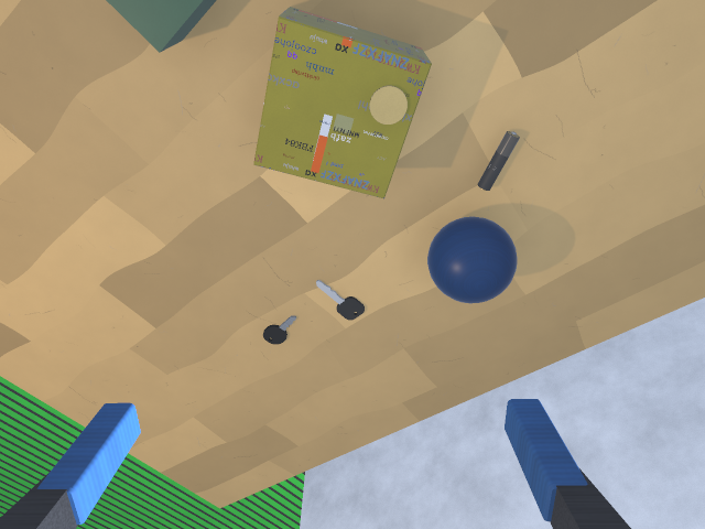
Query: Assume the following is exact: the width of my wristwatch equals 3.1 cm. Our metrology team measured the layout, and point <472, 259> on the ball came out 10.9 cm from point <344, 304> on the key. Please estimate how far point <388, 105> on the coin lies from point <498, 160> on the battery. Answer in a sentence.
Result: The 3D distance between point <388, 105> on the coin and point <498, 160> on the battery comes to 8.5 cm.
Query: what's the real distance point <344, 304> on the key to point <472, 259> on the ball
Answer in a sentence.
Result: A string stretched from point <344, 304> on the key to point <472, 259> on the ball would measure 10.9 cm.
